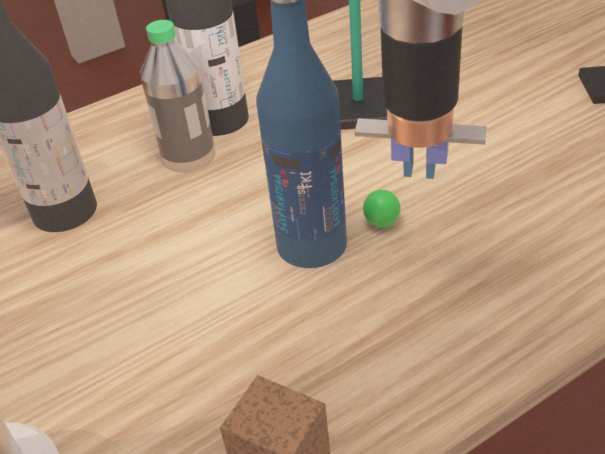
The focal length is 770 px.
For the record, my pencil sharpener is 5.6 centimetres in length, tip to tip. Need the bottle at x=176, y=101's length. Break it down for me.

Depth ≈ 88.9 cm
Edges: (157, 20), (194, 170)
Size in pixels = √((194 − 157)² + (170 − 20)²) = 154 px
Real size = depth × size in pixels ÷ focal length = 88.9 × 154 ÷ 770 = 17.8 cm
